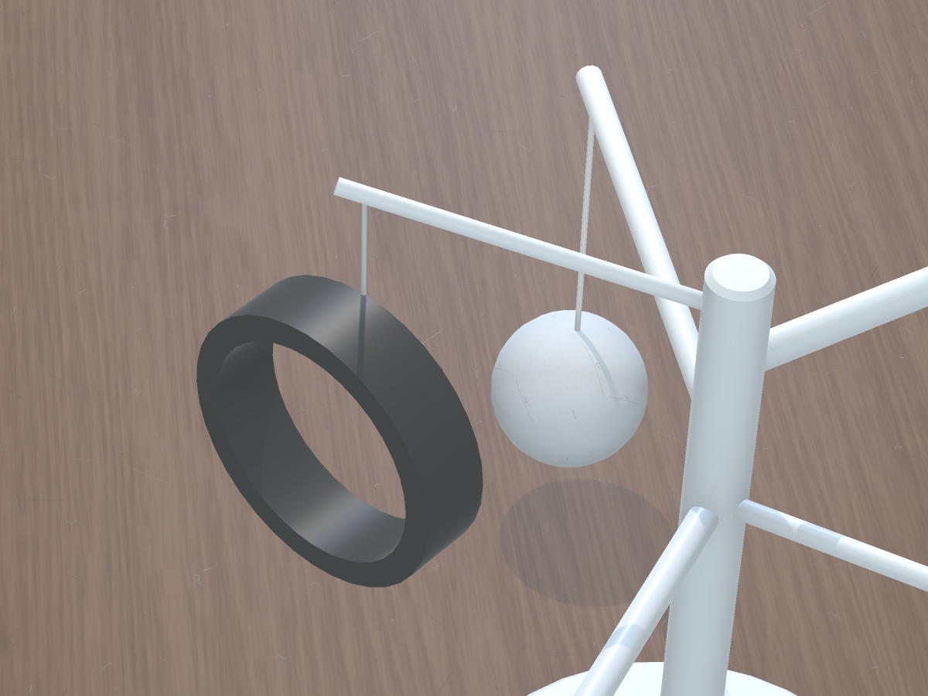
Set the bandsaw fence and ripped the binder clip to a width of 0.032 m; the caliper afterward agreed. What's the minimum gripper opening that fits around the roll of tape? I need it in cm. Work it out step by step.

Distance ≈ 93.7 cm
Endpoints: (244, 305), (436, 555)
Size in pixels = √((436 - 244)² + (555 - 305)²) = 315 px
Focal length ≈ 3210 px
Real size = distance · size in pixels / focal length = 93.7 · 315 / 3210 = 9.2 cm
